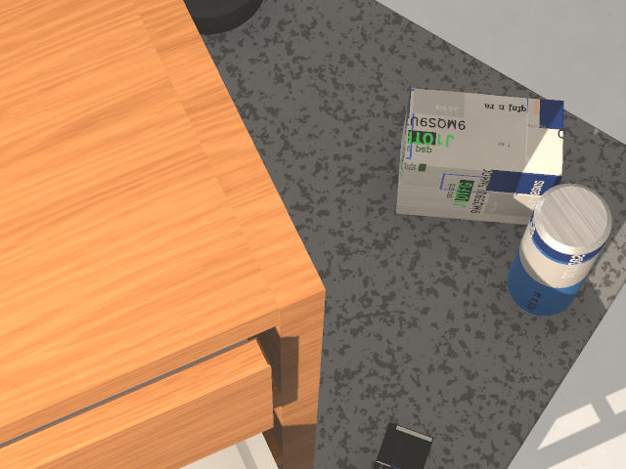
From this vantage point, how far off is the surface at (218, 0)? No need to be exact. 44 inches
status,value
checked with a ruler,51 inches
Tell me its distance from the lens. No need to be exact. 51 inches
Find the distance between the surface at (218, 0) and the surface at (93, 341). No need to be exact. 31 inches
